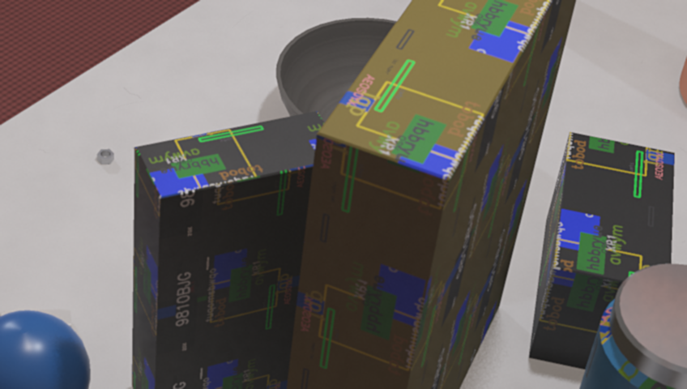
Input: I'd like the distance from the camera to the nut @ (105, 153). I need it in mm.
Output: It's roughly 961 mm from the lens.
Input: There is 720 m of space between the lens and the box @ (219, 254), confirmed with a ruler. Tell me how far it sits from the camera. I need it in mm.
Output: I think there's been a mix-up: it looks like 724 mm, not 720 m.
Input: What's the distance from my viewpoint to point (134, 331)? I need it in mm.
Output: 788 mm or so.
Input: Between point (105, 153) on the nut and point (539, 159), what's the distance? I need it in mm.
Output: About 290 mm apart.
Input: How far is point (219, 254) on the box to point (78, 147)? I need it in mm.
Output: 274 mm or so.
